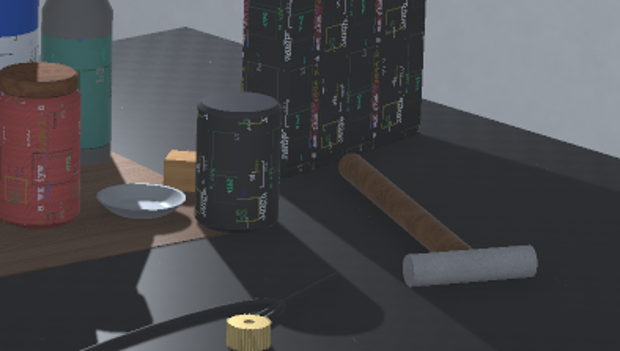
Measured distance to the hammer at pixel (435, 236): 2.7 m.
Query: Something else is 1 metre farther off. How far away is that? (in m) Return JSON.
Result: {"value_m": 3.7}
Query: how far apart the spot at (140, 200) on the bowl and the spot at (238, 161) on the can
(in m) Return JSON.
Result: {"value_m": 0.15}
